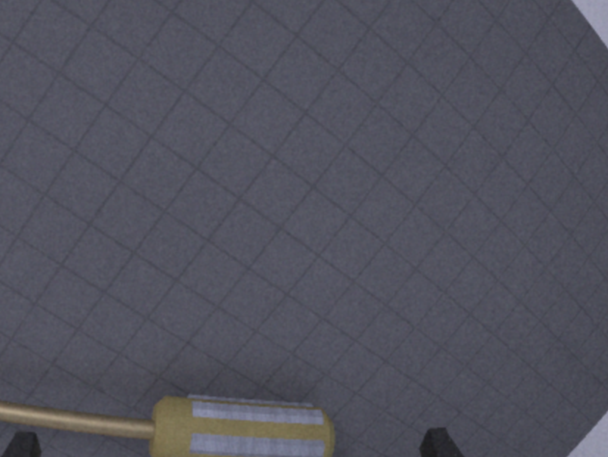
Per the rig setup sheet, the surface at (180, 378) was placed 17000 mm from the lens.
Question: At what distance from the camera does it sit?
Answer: I think there's been a mix-up: it looks like 171 mm, not 17000 mm.

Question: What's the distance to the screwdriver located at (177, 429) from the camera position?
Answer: about 154 mm

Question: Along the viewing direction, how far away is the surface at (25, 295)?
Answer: about 150 mm

